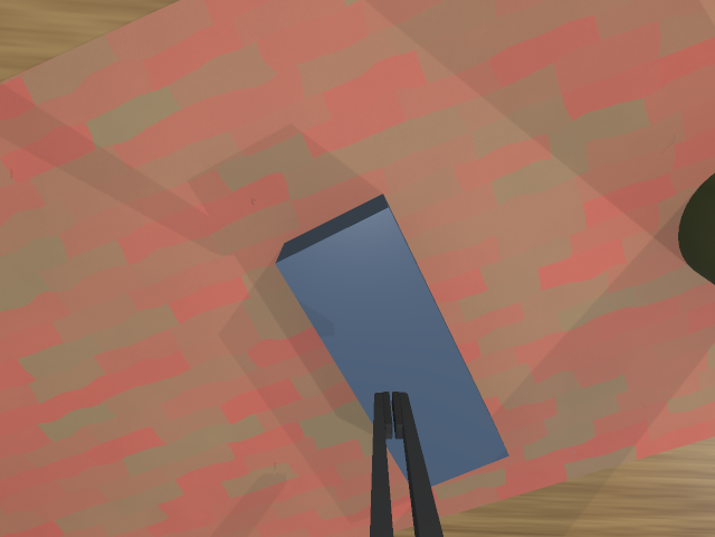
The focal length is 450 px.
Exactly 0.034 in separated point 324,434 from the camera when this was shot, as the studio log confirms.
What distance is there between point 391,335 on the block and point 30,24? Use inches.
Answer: 6.3 in
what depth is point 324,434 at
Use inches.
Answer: Roughly 8.1 in. The 0.034 in figure must have the wrong number or unit.
